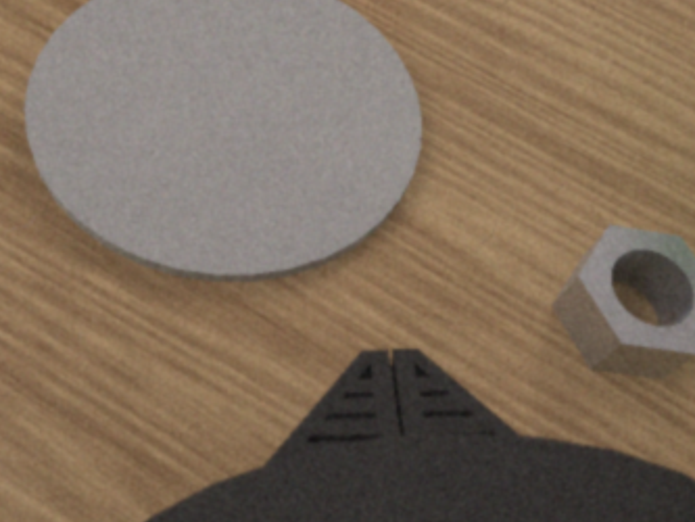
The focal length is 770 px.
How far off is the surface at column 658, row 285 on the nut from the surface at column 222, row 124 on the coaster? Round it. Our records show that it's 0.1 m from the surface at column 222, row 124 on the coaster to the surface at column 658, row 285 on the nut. I get 0.1 m.
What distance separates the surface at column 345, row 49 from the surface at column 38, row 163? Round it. It comes to 0.08 m.
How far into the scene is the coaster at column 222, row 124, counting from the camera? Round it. It's 0.17 m away.
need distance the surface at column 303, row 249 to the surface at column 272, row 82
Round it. 0.04 m
